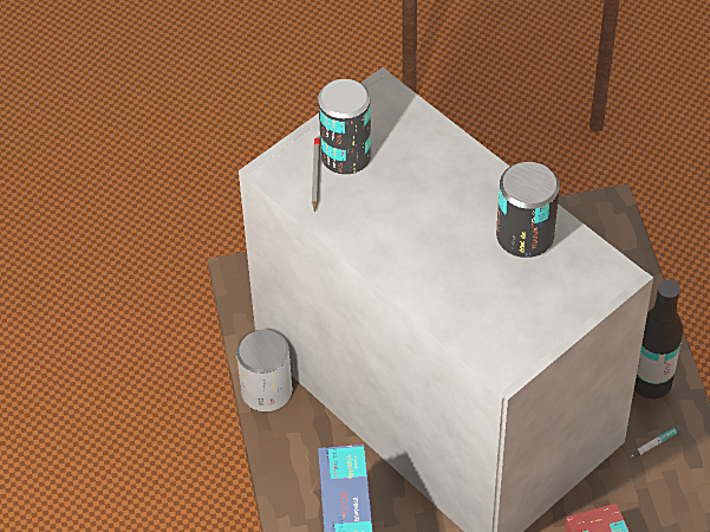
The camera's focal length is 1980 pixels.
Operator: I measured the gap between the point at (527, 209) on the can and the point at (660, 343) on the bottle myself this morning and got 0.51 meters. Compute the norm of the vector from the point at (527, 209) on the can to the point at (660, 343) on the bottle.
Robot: 0.51 meters
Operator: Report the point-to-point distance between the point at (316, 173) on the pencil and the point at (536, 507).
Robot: About 0.68 meters
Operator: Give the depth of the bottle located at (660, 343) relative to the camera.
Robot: About 3.35 meters
